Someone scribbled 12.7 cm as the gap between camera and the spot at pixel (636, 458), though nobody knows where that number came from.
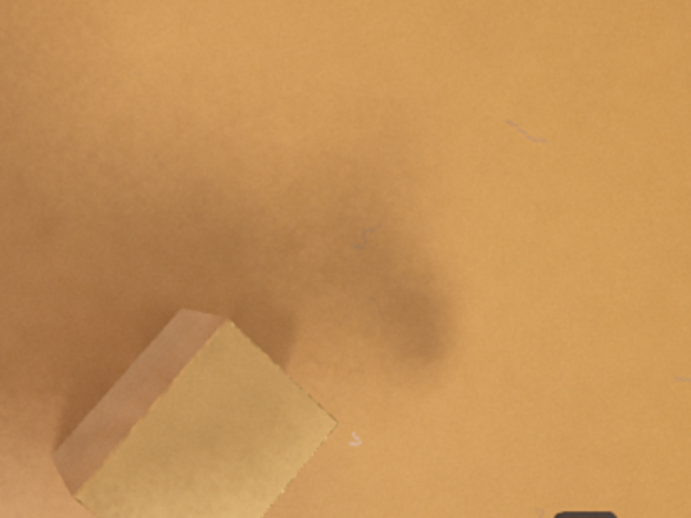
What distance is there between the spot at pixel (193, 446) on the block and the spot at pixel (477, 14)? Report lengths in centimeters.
12.2 cm
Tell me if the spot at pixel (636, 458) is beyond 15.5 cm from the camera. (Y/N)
Y
